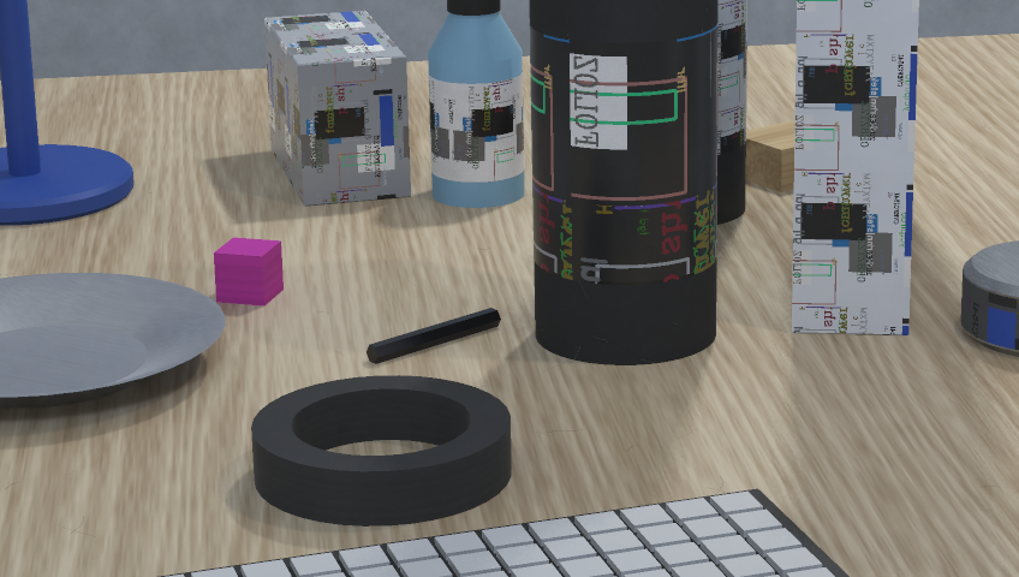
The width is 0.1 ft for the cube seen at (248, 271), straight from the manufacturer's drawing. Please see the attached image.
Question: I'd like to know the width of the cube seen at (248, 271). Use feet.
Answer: 0.1 ft

